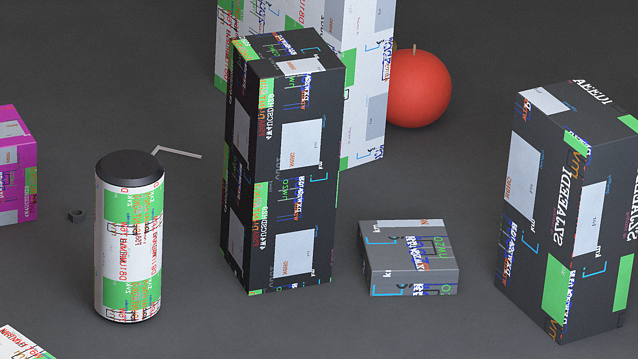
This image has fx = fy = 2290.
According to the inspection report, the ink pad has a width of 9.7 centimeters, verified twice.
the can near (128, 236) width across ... 5 centimeters
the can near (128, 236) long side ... 14 centimeters
